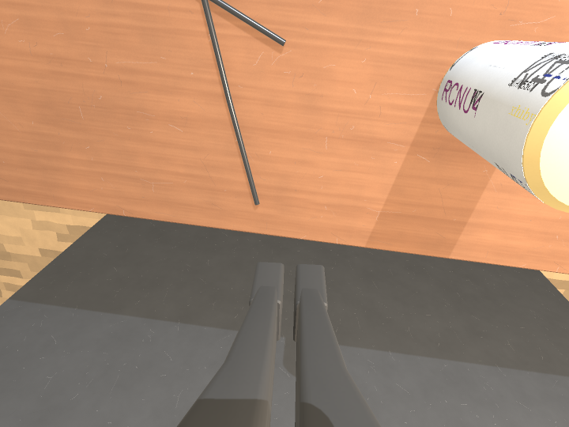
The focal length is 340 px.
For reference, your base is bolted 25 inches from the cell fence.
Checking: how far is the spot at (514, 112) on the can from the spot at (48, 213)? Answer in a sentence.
The distance from the spot at (514, 112) on the can to the spot at (48, 213) is 61.3 inches.
